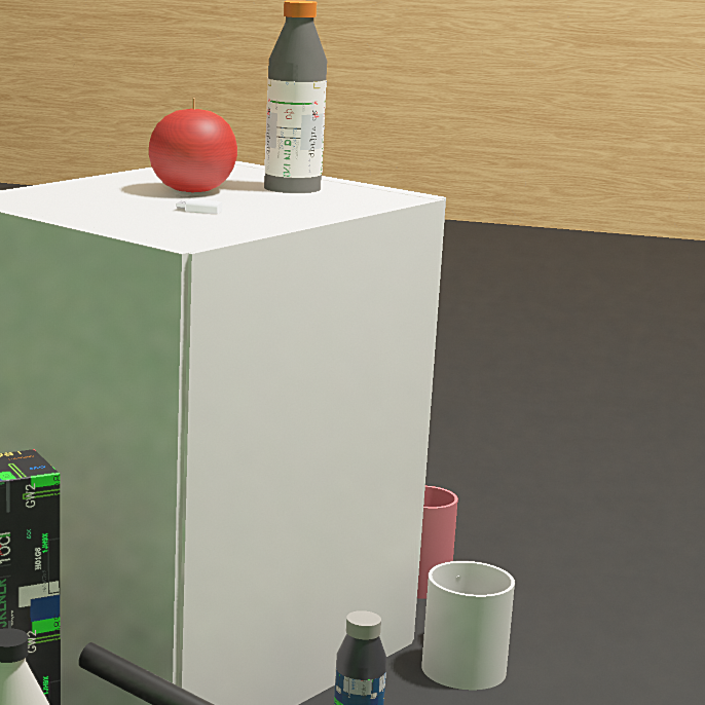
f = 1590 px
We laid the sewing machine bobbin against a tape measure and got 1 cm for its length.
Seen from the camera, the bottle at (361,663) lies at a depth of 138 cm.
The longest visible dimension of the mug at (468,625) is 13 cm.
